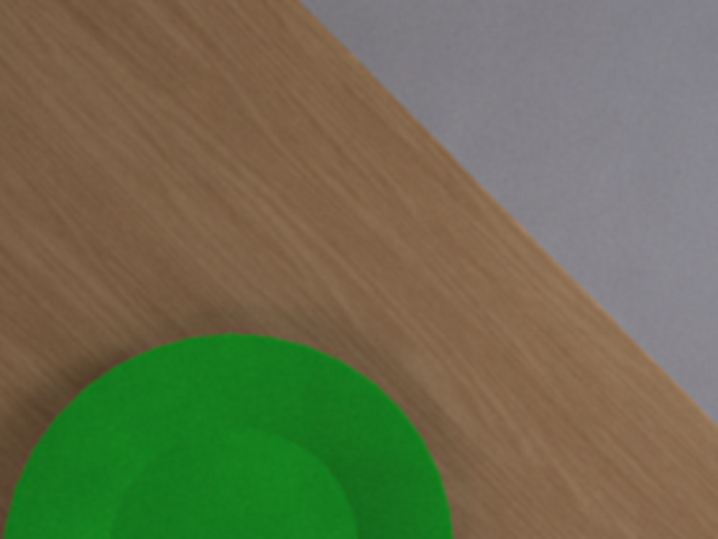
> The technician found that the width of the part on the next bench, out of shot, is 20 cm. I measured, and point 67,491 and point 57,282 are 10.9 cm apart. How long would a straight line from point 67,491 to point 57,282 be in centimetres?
I'll go with the given 10.9 cm.
